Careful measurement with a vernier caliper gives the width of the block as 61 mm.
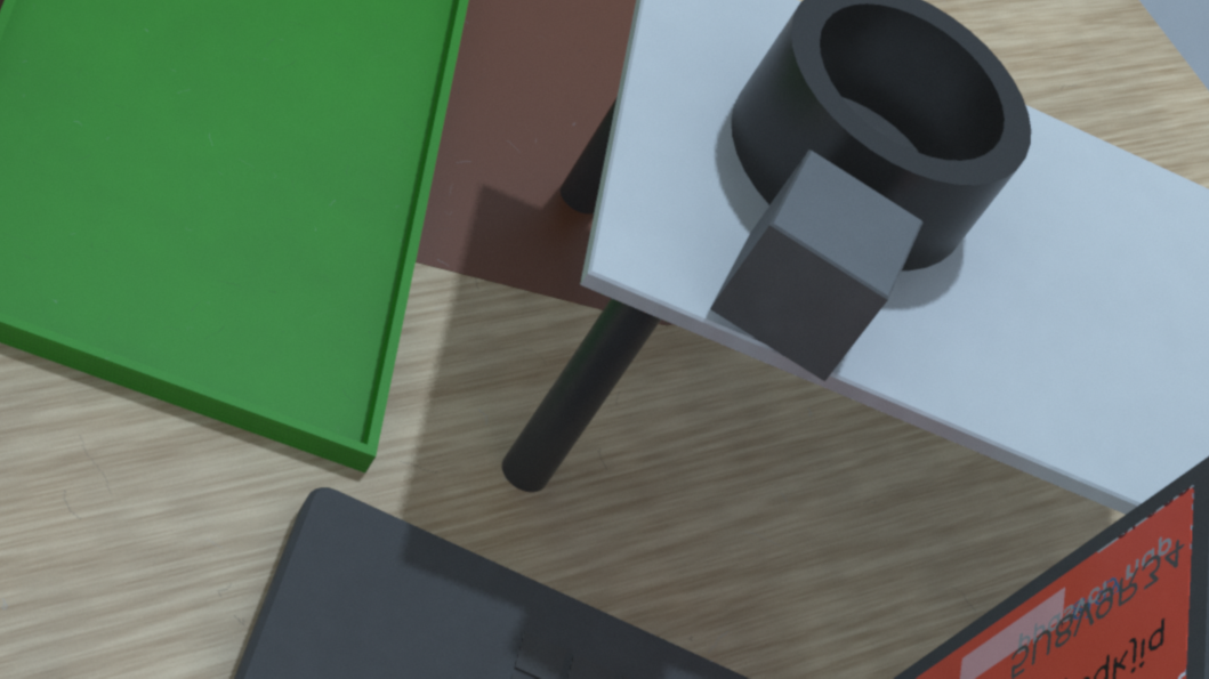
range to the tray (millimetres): 1267
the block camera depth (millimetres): 1096
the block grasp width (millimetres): 61
